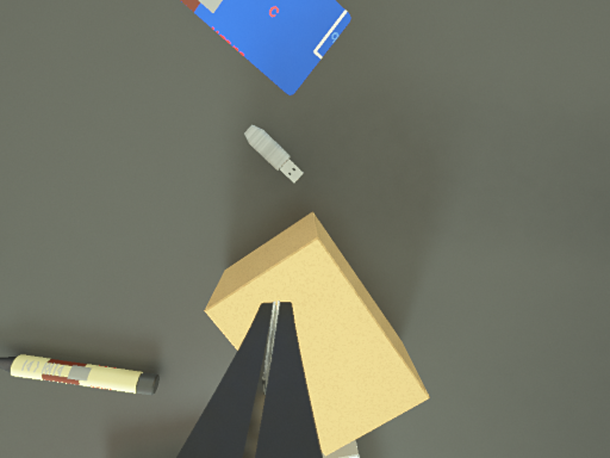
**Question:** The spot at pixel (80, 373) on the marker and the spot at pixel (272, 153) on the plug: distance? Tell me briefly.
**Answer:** roughly 194 millimeters

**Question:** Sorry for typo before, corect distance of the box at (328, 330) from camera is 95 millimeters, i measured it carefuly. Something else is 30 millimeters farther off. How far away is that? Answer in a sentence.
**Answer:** It works out to 125 millimeters.

